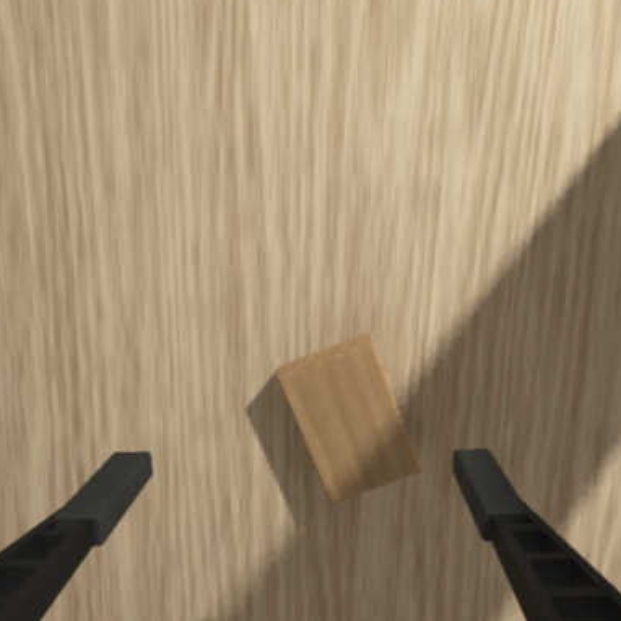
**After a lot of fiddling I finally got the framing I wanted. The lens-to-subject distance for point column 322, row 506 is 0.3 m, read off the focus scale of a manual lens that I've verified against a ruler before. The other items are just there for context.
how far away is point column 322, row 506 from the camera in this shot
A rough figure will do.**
0.3 m.

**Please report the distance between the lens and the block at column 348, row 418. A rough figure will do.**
0.27 m.

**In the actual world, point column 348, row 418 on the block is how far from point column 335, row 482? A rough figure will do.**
0.03 m.

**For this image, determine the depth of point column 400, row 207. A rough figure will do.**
0.27 m.

